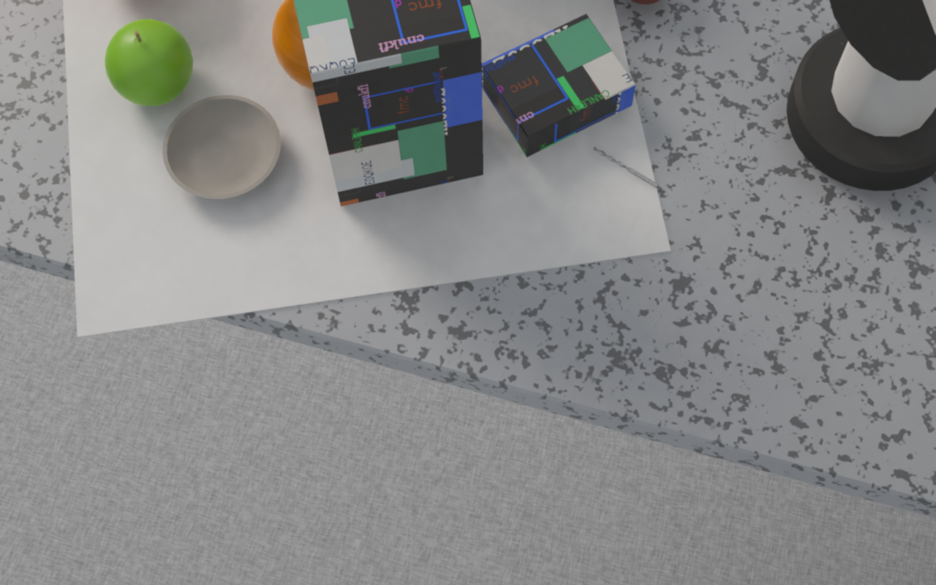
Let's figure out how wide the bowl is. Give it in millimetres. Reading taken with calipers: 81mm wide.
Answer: 81
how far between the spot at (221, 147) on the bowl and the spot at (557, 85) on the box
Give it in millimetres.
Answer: 238
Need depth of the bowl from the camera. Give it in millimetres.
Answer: 969
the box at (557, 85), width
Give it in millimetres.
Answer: 90
